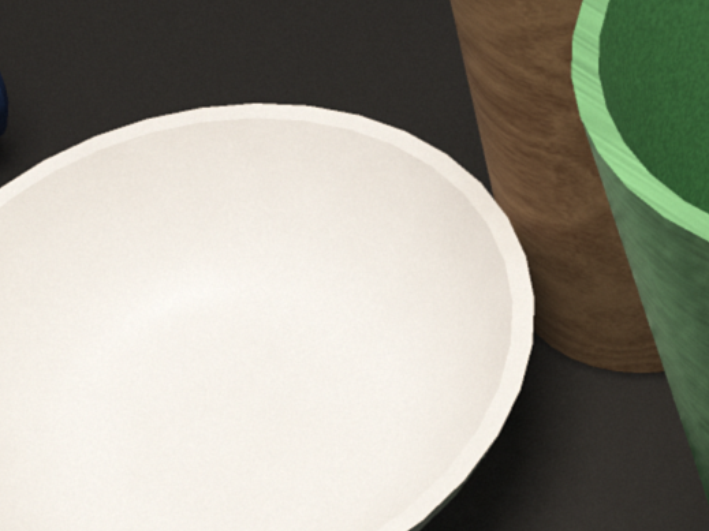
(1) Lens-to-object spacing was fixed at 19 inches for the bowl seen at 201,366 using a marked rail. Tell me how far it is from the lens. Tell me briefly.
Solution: I'll go with the given 19 inches.
